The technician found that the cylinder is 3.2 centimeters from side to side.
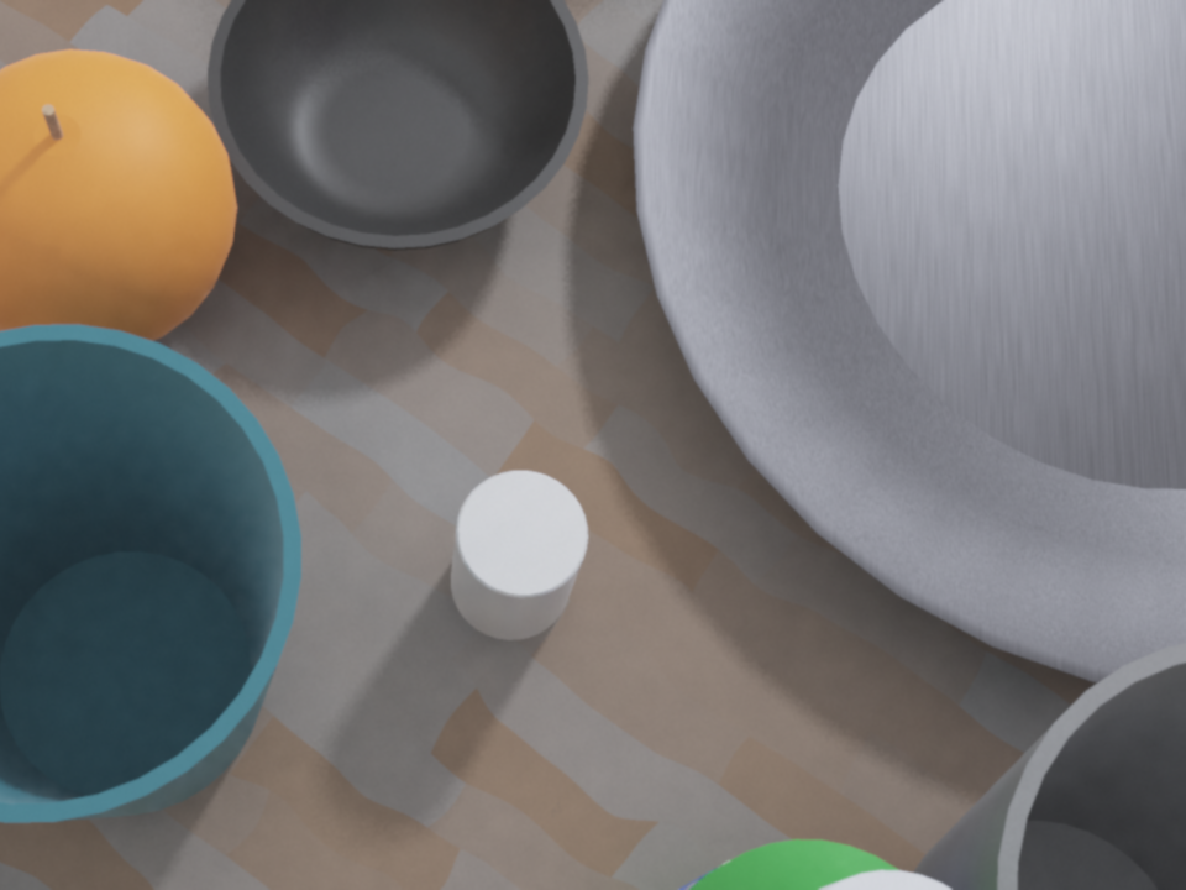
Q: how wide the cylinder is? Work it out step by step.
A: Physical size = 3.2 cm (given)
No estimate is needed, so the answer is 3.2 cm.
